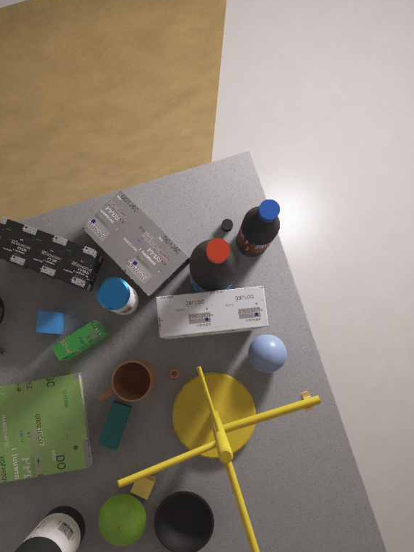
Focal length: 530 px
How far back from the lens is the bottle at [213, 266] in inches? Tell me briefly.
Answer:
Roughly 28.2 inches.
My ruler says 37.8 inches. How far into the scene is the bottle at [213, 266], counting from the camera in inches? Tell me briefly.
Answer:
It's 37.8 inches.
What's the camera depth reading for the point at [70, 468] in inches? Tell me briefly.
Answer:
47.3 inches.
